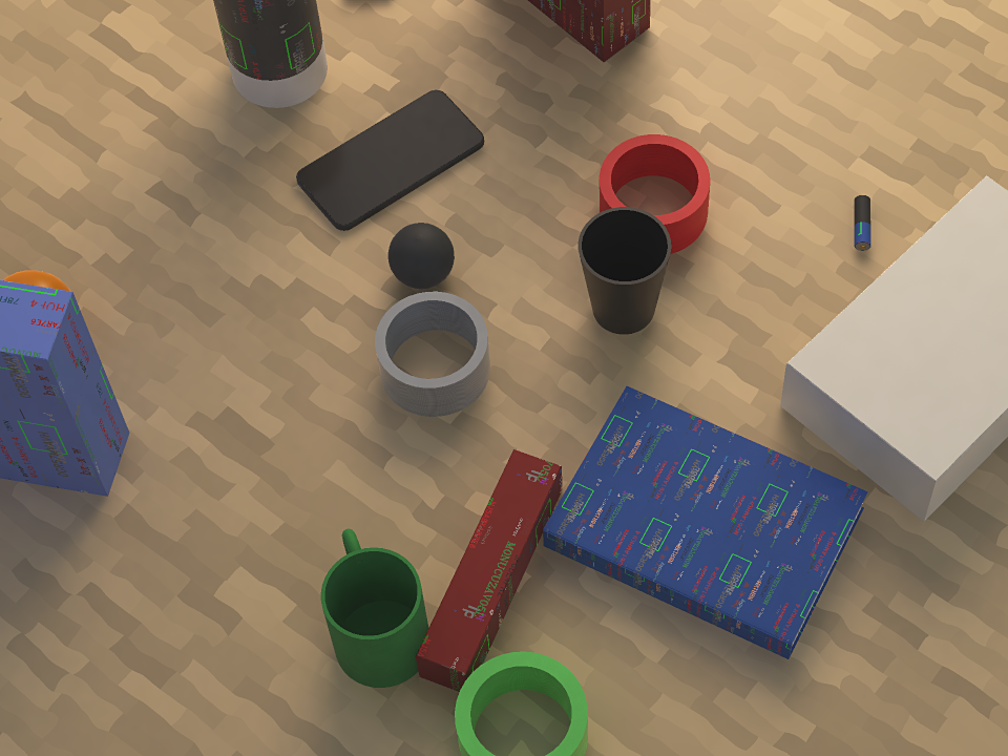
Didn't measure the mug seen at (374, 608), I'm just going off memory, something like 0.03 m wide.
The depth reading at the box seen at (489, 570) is 1.65 m.
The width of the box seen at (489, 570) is 0.05 m.
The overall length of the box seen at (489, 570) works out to 0.2 m.
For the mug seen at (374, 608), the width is 0.08 m.
